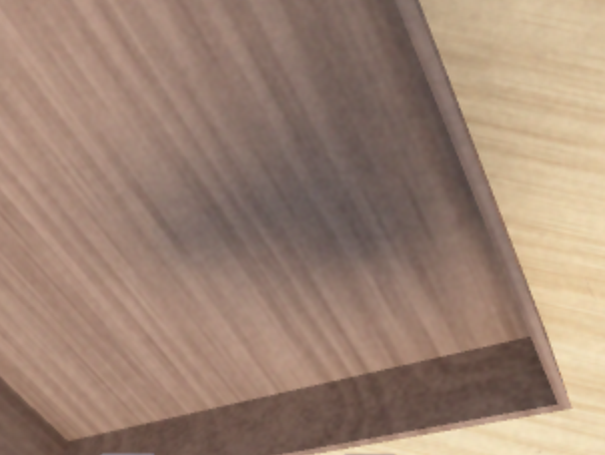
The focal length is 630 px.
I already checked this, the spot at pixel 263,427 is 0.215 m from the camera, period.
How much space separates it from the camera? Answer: 0.215 m
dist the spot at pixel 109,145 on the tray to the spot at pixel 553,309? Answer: roughly 0.137 m
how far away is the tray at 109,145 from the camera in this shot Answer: roughly 0.164 m
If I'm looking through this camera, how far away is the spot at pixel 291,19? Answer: roughly 0.142 m
